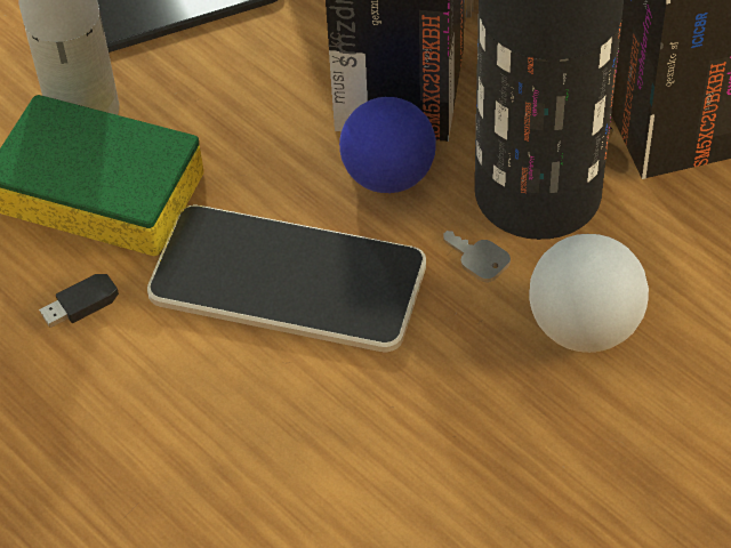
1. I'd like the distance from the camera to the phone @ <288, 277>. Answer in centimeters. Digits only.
102
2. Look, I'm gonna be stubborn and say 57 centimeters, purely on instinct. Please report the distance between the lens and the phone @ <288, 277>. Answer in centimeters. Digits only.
102
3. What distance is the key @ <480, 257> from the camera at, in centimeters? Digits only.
103
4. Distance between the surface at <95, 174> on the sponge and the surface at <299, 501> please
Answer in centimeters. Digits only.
23.7
